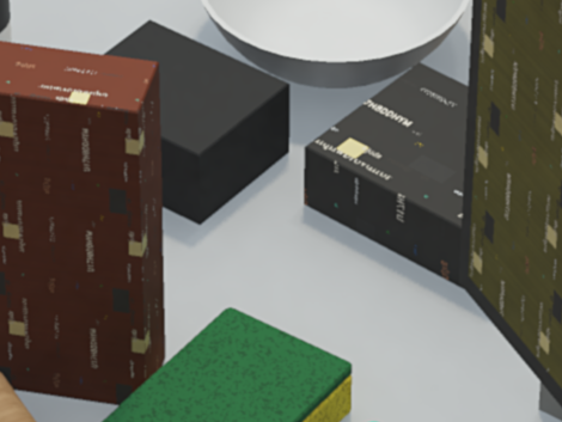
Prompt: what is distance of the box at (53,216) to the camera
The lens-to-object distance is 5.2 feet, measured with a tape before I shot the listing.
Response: 5.2 feet

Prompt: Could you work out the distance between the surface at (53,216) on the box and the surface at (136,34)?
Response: 0.8 feet

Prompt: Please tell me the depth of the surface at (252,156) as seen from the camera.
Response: 5.8 feet

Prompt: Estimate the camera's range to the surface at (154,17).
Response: 6.2 feet

